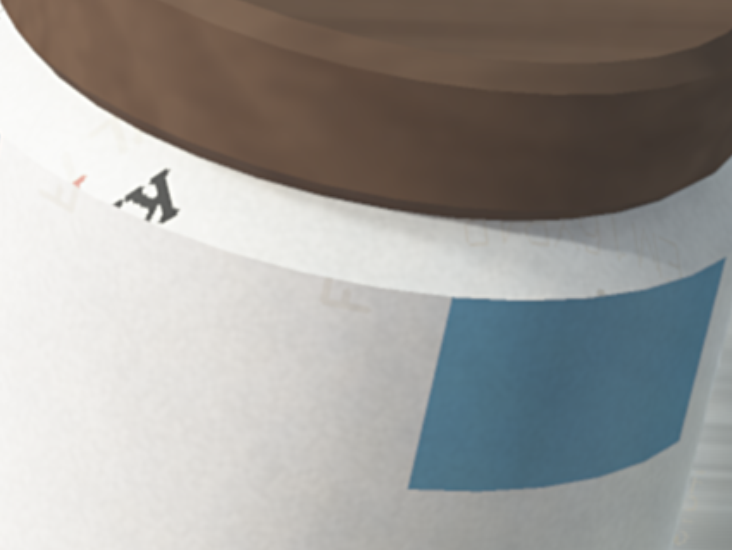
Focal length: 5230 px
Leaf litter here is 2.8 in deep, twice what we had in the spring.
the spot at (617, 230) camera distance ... 17.9 in.
